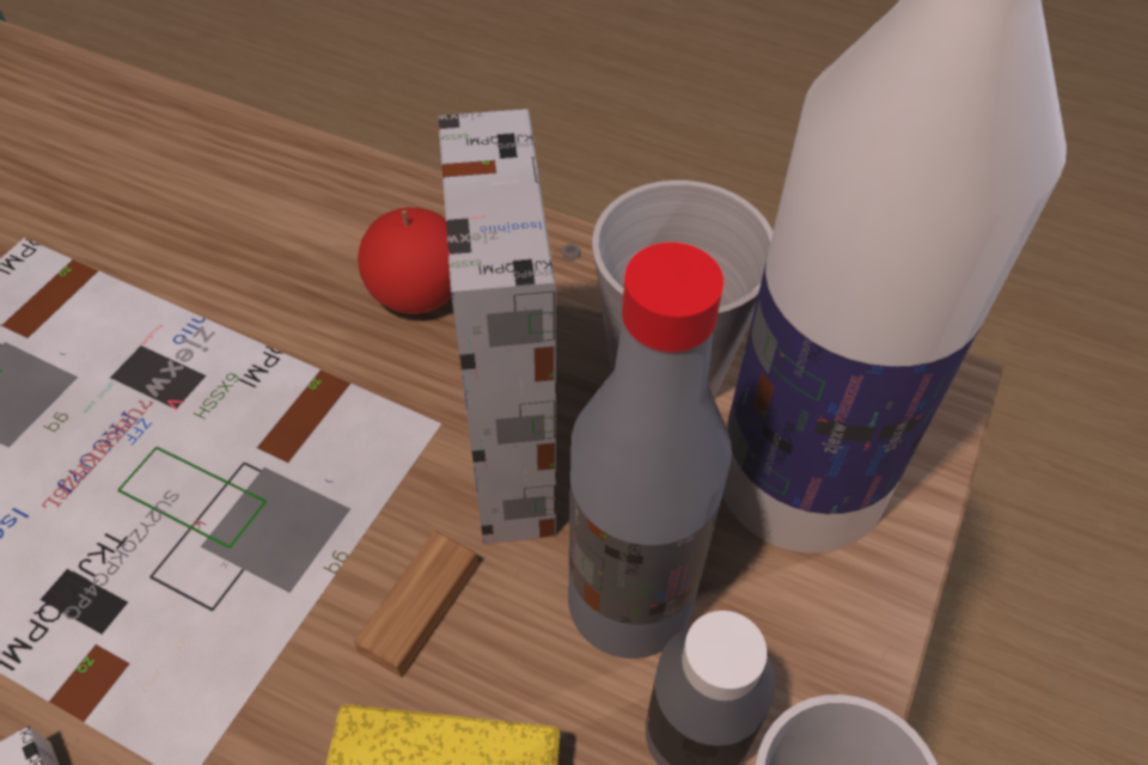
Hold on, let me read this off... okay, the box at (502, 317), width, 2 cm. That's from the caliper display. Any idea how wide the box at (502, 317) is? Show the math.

Real span ≈ 2.0 cm, as given
No estimate is needed, so the answer is 2.0 cm.
